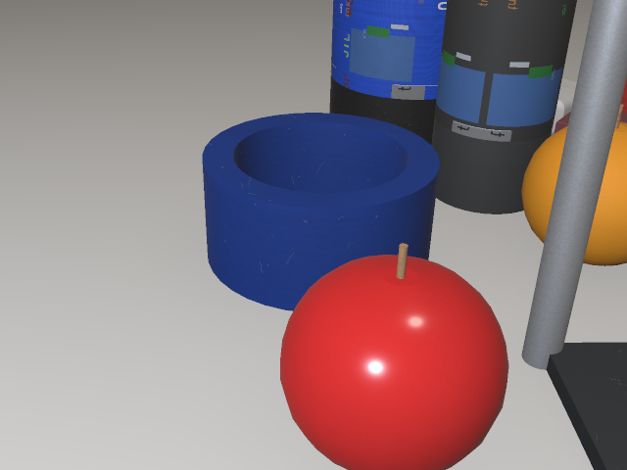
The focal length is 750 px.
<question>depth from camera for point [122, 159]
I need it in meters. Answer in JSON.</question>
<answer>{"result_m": 0.432}</answer>
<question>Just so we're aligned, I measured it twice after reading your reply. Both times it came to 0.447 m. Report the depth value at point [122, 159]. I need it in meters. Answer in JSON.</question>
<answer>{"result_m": 0.447}</answer>
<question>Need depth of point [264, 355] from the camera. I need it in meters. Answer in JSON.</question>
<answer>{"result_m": 0.289}</answer>
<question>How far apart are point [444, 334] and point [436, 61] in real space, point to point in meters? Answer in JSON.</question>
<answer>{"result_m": 0.248}</answer>
